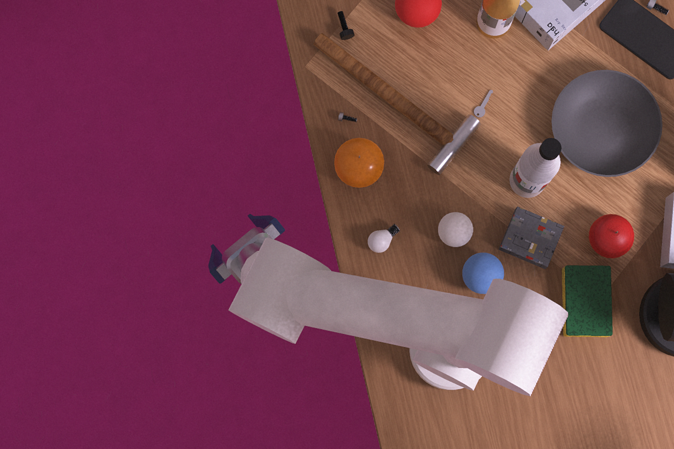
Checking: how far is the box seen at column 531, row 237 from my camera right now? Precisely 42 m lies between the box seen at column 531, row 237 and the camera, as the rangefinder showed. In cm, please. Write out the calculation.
42 m can't be right, so I'll go by the picture.
Real size ≈ 8.4 cm
Endpoints: (507, 227), (555, 247)
Apparent size = sqrt((555 - 507)^2 + (247 - 227)^2) = 52 px
Focal length ≈ 1180 px
Depth = focal length * real size / apparent size = 1180 * 8.4 / 52 = 190.6 cm
